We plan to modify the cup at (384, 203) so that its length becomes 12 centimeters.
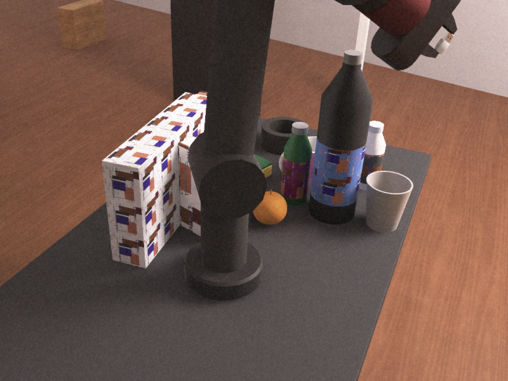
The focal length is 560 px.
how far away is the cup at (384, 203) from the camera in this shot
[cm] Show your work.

Real size ≈ 11.2 cm
Opposite edges: (388, 232), (390, 171)
Size in pixels = √((390 - 388)² + (232 - 171)²) = 61 px
Distance = focal length × real size / size in pixels = 560 × 11.2 / 61 = 102.8 cm
